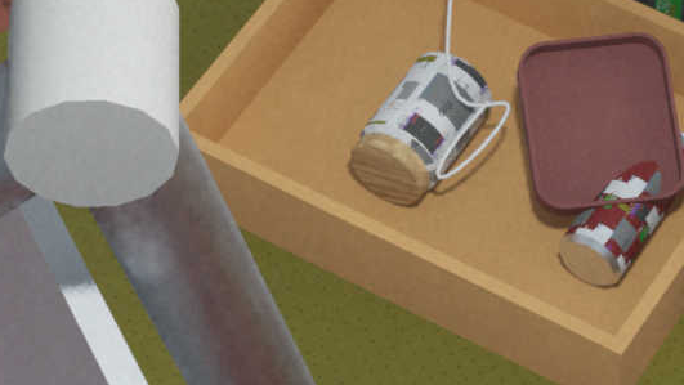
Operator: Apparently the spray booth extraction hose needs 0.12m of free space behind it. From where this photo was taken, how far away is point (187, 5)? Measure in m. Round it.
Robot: About 2.5m.
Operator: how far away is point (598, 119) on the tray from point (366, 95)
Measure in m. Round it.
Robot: About 0.2m.
